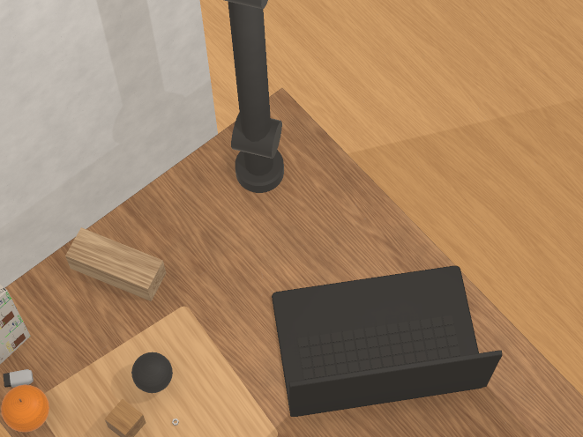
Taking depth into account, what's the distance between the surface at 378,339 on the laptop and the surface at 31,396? 57 centimeters.
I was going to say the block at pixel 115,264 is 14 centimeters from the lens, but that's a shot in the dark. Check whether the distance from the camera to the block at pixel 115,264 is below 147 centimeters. No.
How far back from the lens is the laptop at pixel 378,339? 238 centimeters.
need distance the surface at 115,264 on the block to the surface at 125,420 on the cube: 27 centimeters.
